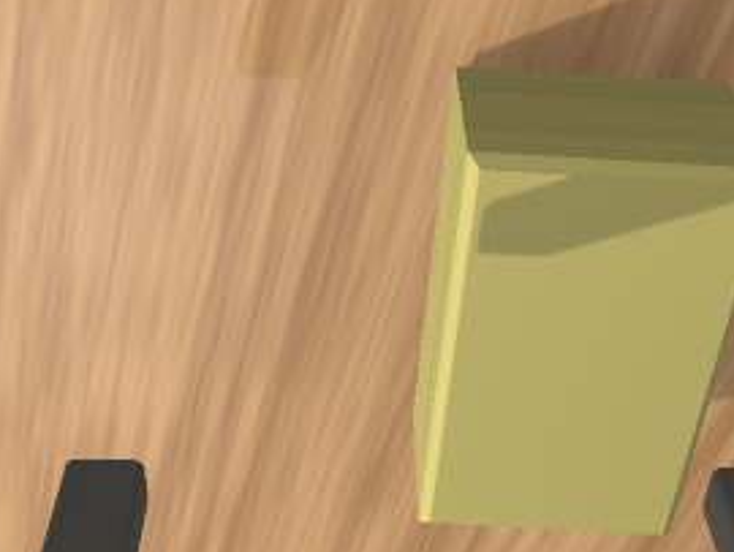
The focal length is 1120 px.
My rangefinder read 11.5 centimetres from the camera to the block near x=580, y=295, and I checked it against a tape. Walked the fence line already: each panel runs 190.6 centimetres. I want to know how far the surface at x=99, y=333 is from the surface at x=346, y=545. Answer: approx. 5.1 centimetres
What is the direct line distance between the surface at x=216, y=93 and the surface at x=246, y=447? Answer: approx. 5.5 centimetres
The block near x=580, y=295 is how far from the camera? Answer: 11.5 centimetres
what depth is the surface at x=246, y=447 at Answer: approx. 15.7 centimetres
